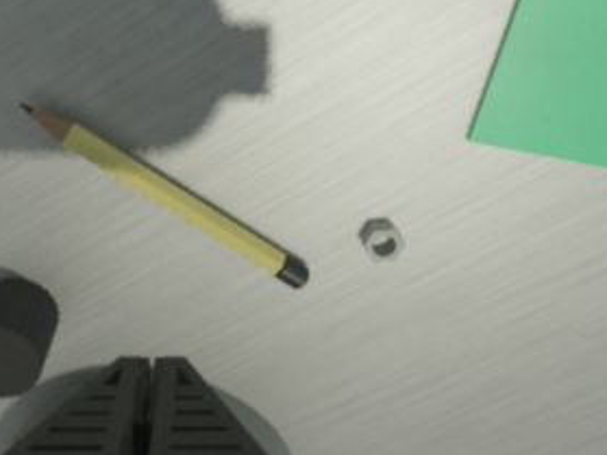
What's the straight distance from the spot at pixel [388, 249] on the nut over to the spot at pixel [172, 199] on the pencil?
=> 2.4 inches
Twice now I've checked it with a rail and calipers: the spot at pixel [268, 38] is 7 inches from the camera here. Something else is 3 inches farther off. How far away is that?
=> 10 inches
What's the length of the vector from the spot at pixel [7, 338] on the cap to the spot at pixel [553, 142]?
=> 5.8 inches
